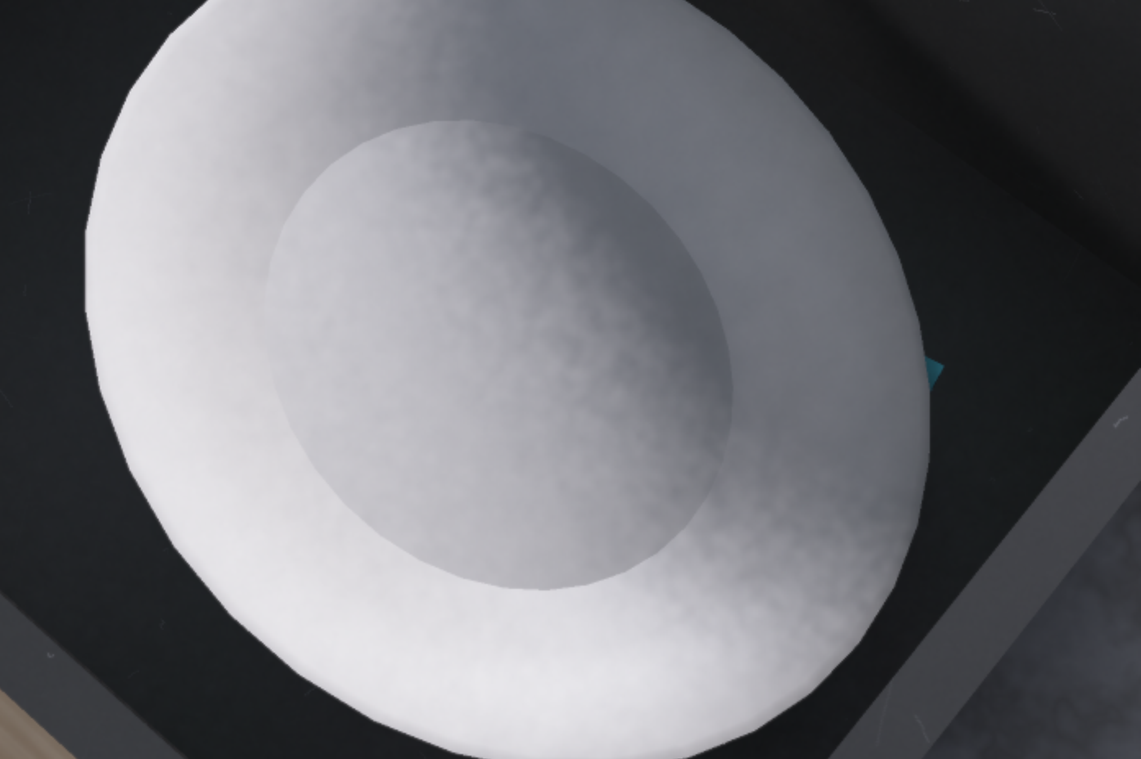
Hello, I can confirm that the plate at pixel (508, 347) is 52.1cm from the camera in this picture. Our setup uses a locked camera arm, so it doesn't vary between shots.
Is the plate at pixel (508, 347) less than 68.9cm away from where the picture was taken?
Yes
